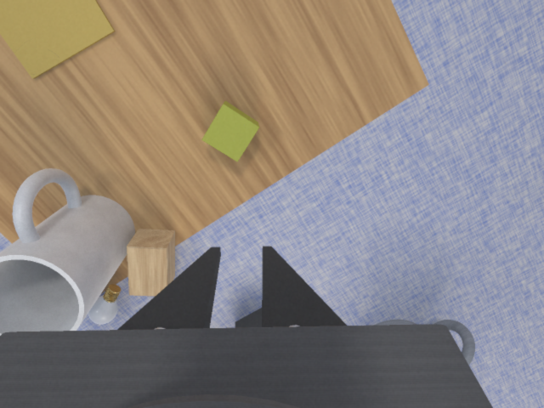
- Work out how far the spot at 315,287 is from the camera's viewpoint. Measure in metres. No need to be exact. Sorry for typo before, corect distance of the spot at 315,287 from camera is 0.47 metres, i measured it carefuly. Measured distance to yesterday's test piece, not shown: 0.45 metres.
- 0.47 metres
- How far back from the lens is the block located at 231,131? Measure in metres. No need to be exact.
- roughly 0.35 metres
